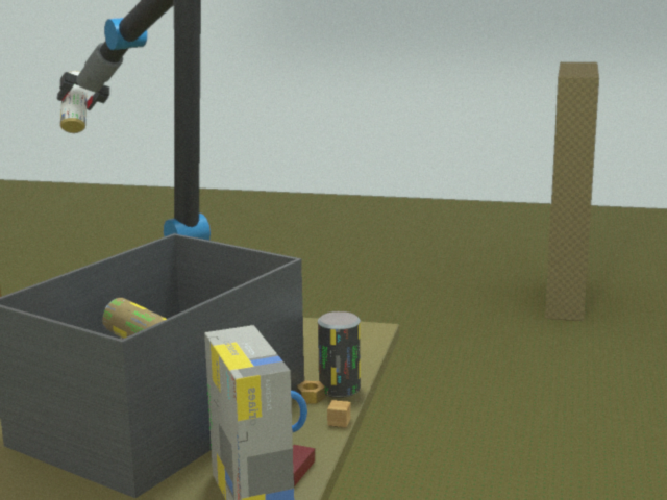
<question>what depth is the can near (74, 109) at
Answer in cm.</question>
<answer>213 cm, roughly.</answer>
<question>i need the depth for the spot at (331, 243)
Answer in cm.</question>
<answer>The camera is 519 cm from the spot at (331, 243).</answer>
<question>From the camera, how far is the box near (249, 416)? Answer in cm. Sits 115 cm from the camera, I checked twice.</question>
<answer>Based on your figure, 115 cm.</answer>
